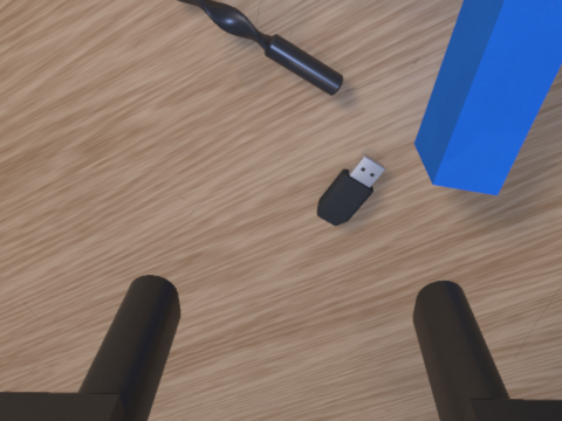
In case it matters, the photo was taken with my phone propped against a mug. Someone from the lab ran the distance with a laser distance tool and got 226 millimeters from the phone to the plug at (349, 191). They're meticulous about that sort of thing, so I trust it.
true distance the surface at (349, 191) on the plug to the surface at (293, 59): 70 millimeters
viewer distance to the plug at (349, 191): 226 millimeters
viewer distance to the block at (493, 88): 164 millimeters
